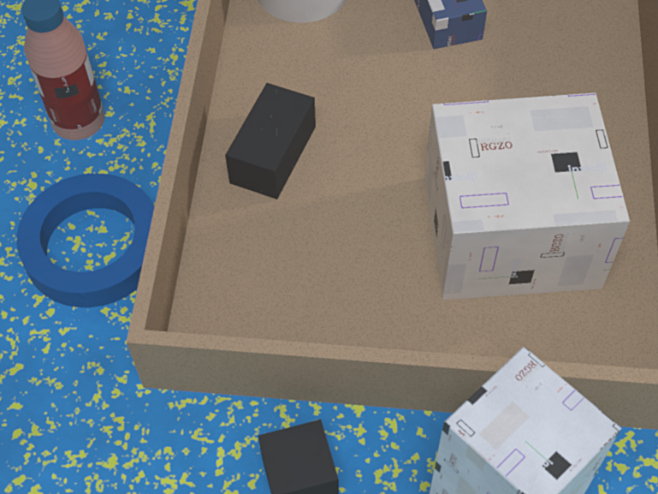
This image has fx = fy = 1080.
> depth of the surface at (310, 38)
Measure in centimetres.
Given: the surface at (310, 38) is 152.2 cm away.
152.2 cm
